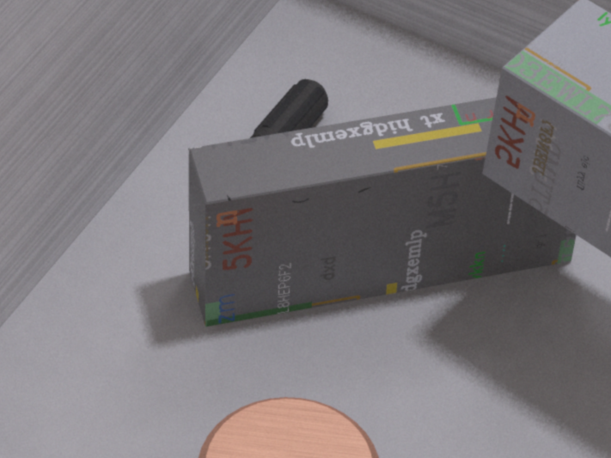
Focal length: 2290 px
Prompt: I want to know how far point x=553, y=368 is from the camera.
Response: The depth is 113.4 centimetres.

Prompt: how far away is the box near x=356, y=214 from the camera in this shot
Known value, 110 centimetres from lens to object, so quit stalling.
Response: The depth is 110 centimetres.

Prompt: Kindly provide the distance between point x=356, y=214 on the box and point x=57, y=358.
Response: 16.4 centimetres

